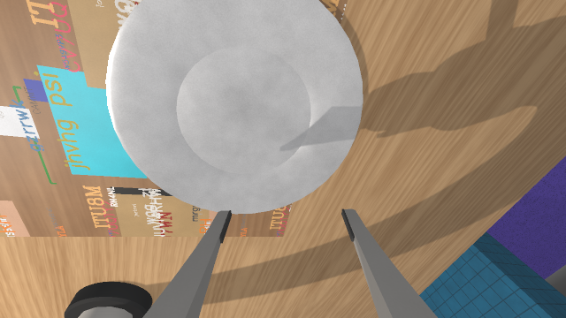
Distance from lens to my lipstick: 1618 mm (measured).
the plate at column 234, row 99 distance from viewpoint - 179 mm
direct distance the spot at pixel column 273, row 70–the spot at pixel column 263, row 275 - 278 mm
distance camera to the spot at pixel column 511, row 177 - 296 mm
